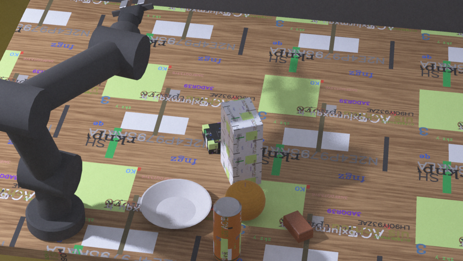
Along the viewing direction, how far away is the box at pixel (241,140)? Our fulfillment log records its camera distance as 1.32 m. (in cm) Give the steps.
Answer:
Distance from the camera ≈ 132.0 cm (your figure)
Answer: 132.0 cm
